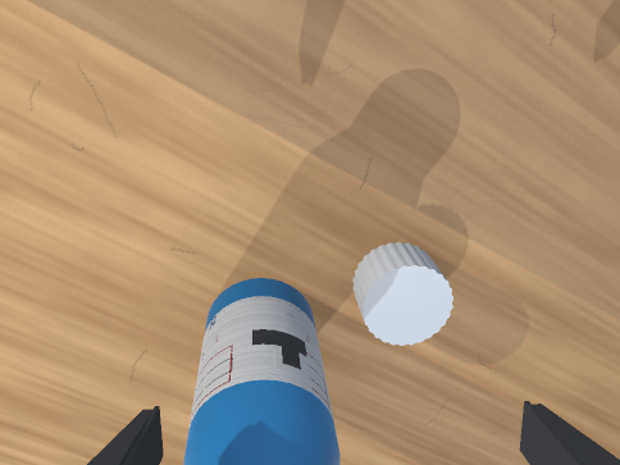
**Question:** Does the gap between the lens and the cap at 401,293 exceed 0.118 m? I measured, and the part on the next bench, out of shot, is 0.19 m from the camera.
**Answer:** Yes

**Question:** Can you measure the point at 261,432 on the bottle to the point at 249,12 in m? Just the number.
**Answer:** 0.127

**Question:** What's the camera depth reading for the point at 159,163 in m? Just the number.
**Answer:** 0.182

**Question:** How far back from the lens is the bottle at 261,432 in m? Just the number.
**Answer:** 0.128

